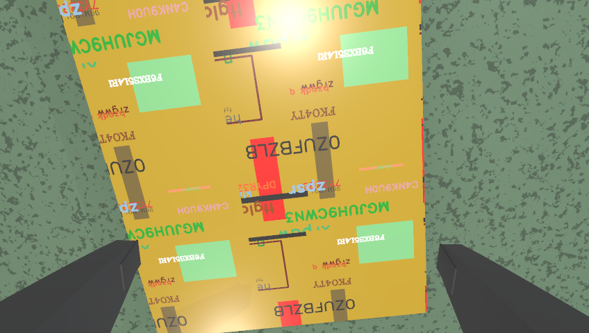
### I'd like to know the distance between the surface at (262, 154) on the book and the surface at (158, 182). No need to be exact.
About 5 cm

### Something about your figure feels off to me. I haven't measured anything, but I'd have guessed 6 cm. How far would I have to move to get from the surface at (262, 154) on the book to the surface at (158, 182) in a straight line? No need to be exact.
About 5 cm

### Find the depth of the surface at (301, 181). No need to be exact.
About 18 cm

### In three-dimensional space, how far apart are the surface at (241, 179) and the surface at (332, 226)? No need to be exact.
About 5 cm

